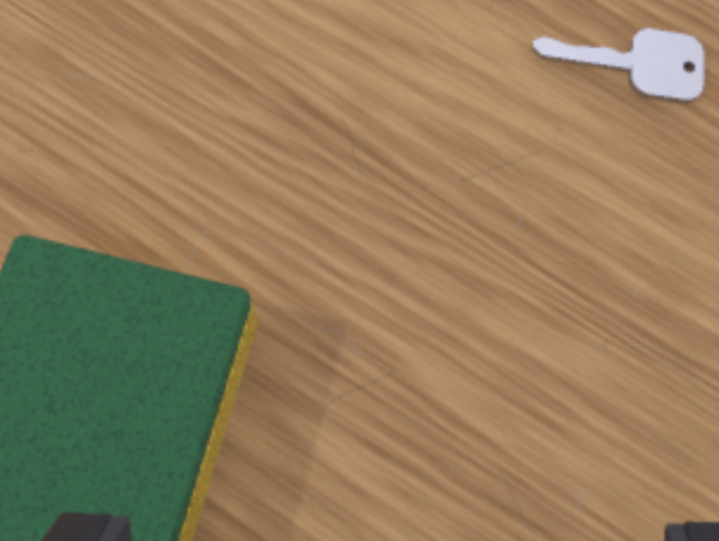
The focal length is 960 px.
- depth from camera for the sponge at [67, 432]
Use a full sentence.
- In camera coordinates, the sponge at [67, 432] has a depth of 8.6 inches.
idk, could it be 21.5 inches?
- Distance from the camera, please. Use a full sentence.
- The distance from the camera to the sponge at [67, 432] is 8.6 inches.
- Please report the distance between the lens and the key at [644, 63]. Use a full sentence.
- The z-distance from the camera to the key at [644, 63] is 10.9 inches.
